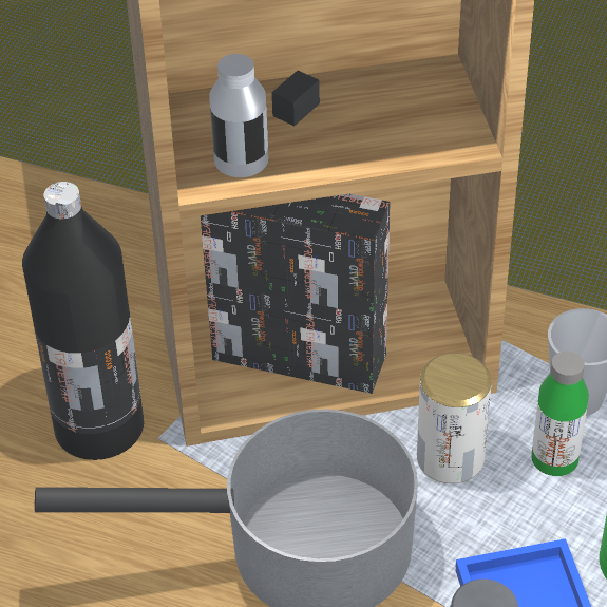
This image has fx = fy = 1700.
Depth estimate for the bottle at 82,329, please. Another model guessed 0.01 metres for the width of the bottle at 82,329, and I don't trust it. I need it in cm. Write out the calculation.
True size ≈ 8.7 cm
Endpoints: (33, 328), (129, 312)
Size in pixels = sqrt((129 - 33)^2 + (328 - 312)^2) = 97 px
Distance from the camera = focal length * true size / size in pixels = 1700 * 8.7 / 97 = 152.5 cm
